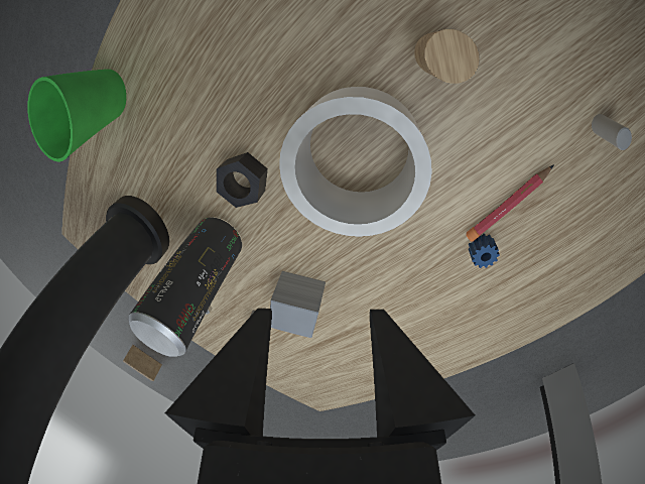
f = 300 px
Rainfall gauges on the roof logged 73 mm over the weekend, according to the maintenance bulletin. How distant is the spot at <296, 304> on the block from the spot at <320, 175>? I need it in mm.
124 mm
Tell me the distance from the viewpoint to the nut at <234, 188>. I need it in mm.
247 mm
